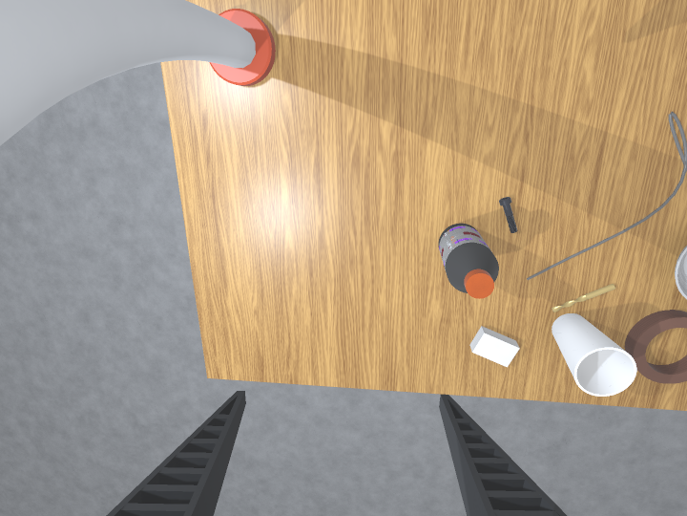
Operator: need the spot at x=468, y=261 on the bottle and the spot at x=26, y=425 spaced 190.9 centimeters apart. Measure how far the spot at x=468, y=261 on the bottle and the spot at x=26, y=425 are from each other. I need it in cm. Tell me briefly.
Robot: It comes to 219.3 centimeters.
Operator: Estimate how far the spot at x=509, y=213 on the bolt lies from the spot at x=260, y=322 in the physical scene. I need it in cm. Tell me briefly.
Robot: Close to 42.2 centimeters.
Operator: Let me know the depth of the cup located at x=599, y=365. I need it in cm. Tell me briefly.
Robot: I'd say 55.4 centimeters.
